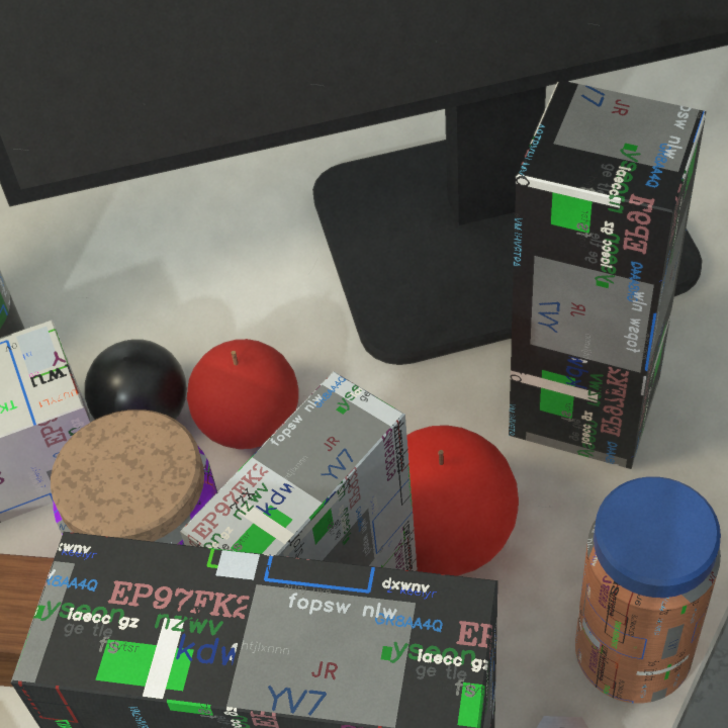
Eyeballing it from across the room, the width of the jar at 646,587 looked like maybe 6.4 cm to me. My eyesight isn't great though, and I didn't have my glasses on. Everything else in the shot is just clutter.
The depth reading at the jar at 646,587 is 59.5 cm.
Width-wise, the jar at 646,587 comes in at 5.7 cm.
